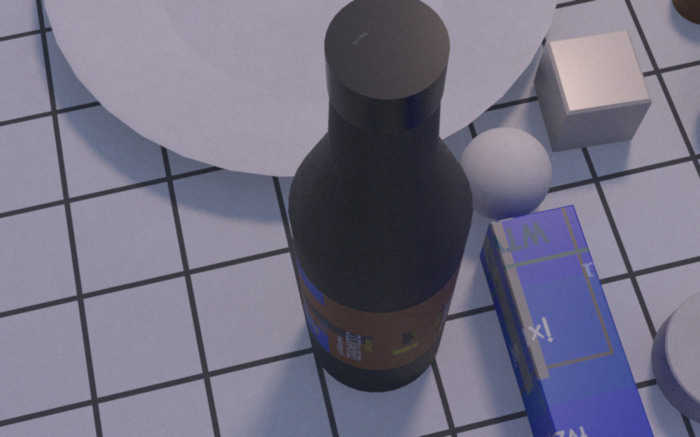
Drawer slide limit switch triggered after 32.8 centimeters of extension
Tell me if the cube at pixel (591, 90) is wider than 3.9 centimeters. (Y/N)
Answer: Y
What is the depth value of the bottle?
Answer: around 27.9 centimeters
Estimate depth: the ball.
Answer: around 43.2 centimeters
